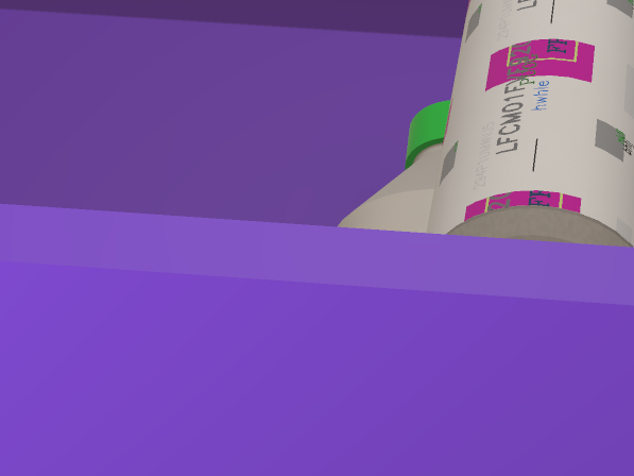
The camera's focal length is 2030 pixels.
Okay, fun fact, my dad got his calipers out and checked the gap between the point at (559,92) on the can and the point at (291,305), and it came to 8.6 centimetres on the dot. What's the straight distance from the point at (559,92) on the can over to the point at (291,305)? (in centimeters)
8.6 centimetres
